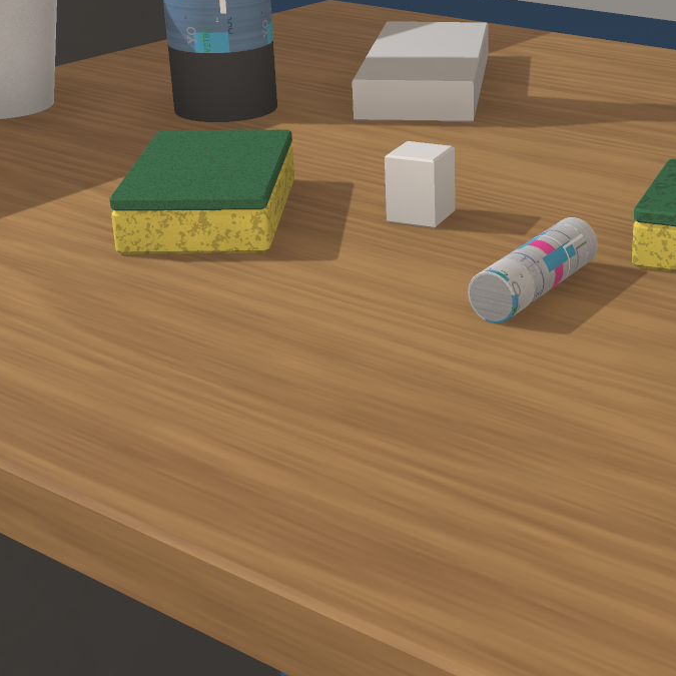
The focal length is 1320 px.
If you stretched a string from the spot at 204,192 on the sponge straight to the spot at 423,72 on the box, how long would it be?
I'd say 23.4 cm.

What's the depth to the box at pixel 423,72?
76.8 cm or so.

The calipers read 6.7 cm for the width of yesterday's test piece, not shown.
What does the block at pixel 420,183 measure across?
Roughly 3.2 cm.

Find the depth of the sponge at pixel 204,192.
56.5 cm.

